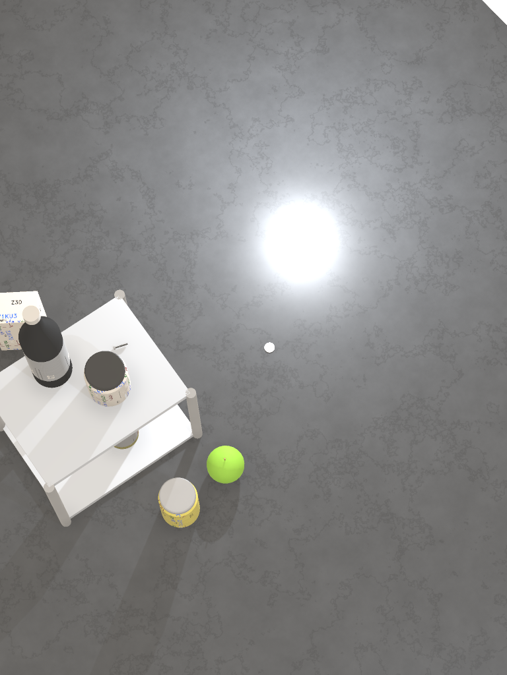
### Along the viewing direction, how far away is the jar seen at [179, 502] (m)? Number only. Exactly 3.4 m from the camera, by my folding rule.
3.4

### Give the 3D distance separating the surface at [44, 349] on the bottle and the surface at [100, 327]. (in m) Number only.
0.24

